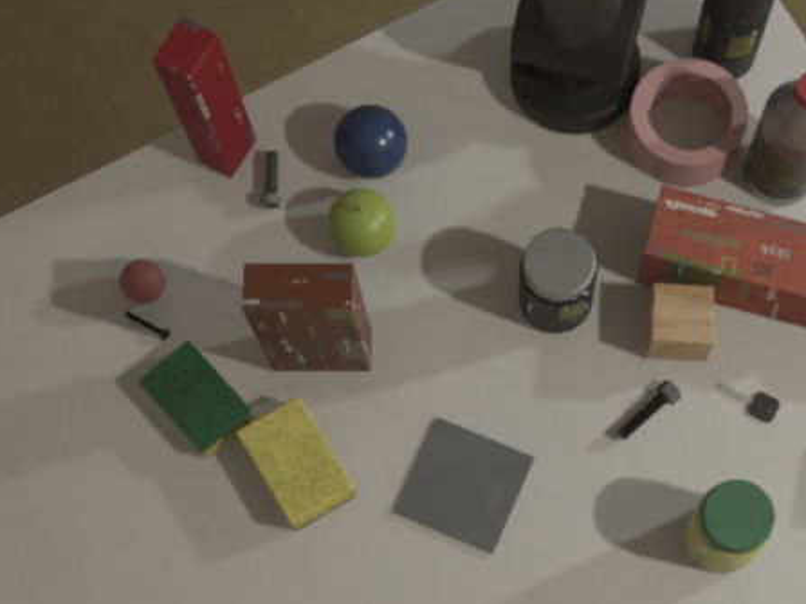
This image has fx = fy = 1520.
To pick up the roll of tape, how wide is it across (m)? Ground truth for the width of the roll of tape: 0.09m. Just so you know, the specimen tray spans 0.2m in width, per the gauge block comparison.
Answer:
0.09
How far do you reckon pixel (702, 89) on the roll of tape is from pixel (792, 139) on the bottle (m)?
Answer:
0.14
